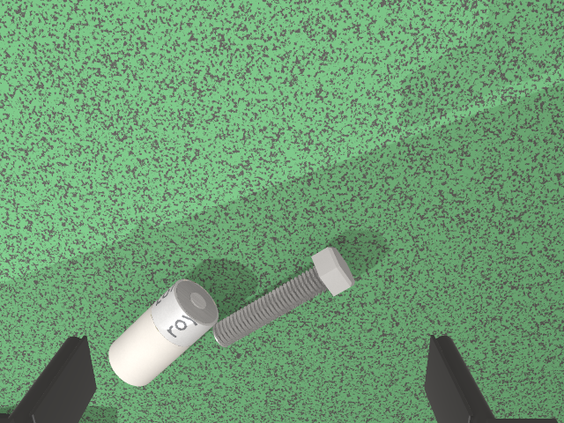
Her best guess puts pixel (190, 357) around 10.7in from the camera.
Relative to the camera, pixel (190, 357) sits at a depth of 11.7in.
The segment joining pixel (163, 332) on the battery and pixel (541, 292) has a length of 8.8in.
